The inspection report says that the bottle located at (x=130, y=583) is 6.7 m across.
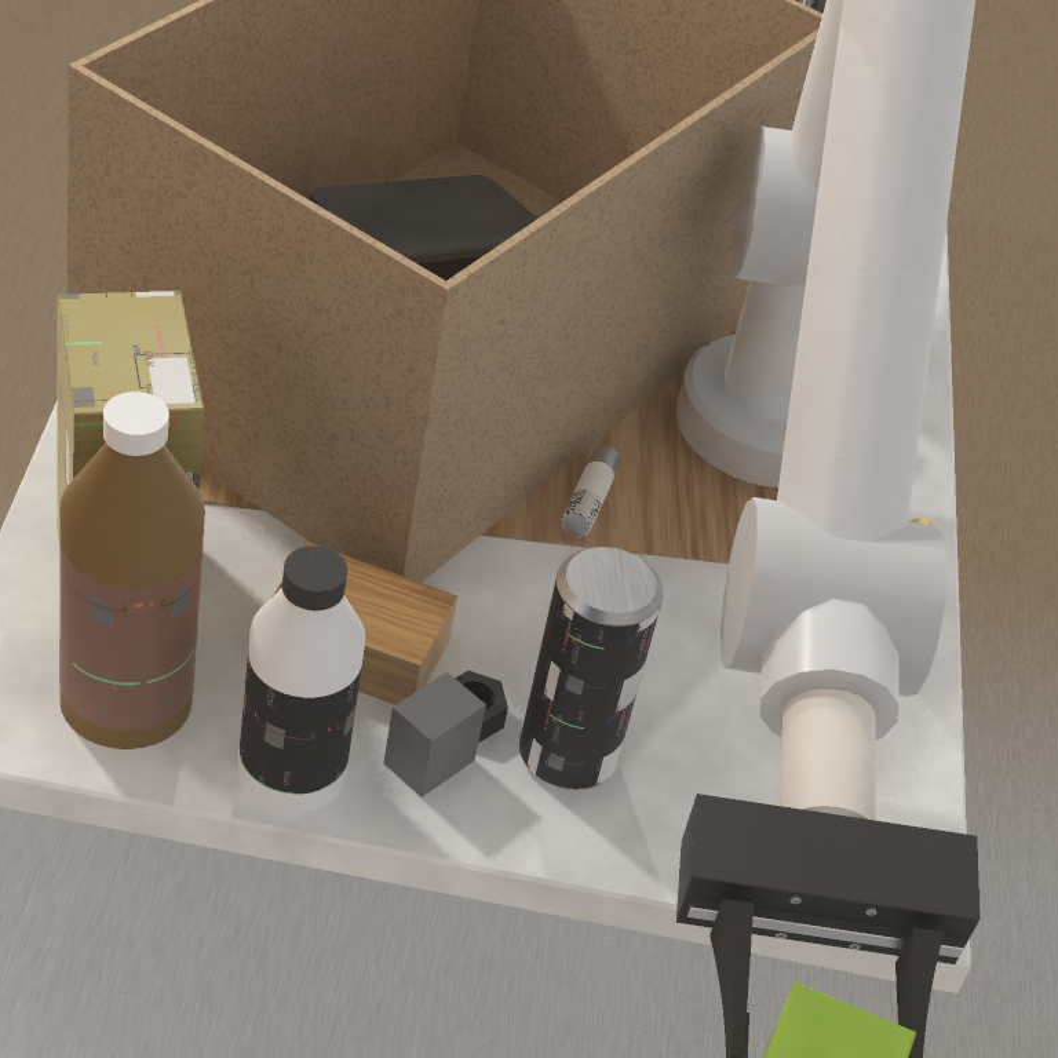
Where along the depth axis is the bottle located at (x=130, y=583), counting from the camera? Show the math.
6.7 m can't be right, so I'll go by the picture.
True size ≈ 6.7 cm
Edge pixels: (60, 568), (200, 572)
Apparent size = √((200 - 60)² + (572 - 568)²) = 140 px
Focal length ≈ 2200 px
Depth = focal length × true size / apparent size = 2200 × 6.7 / 140 = 105.3 cm
